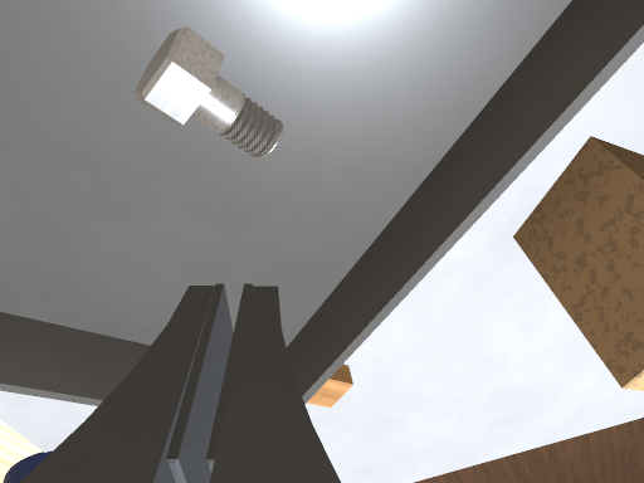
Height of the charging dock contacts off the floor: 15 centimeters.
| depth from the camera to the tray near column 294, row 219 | 22 centimeters |
